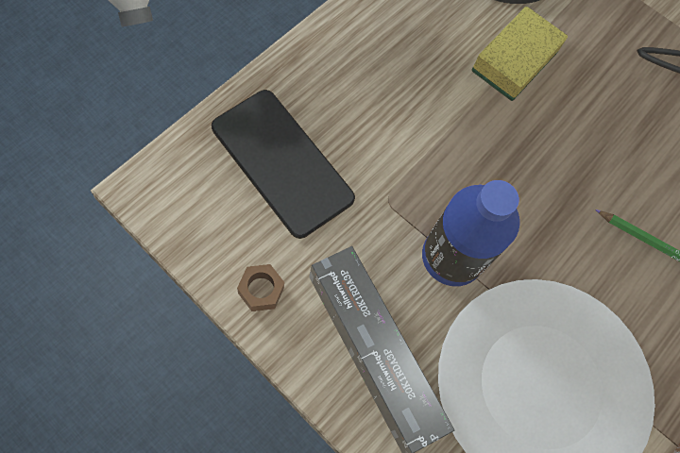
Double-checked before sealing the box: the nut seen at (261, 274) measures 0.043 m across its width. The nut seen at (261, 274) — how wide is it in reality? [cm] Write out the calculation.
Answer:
Actual span ≈ 4.3 cm (your figure)
Answer: 4.3 cm
